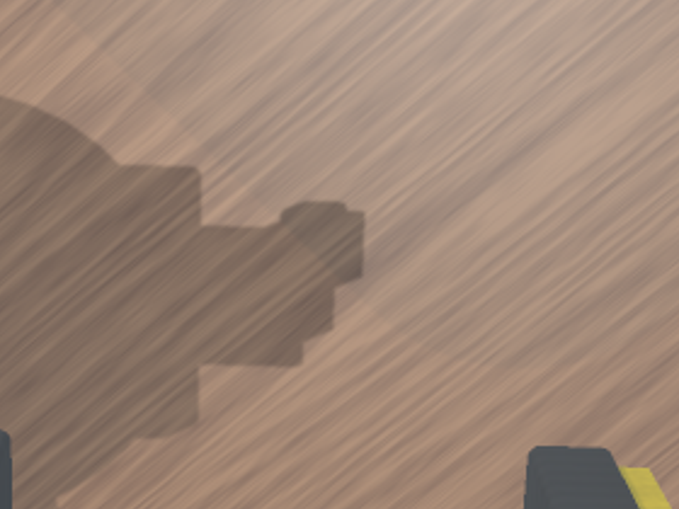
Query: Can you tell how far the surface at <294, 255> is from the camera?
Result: About 23.2 centimetres.
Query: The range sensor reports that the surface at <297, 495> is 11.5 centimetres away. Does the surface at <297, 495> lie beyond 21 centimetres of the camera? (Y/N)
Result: N
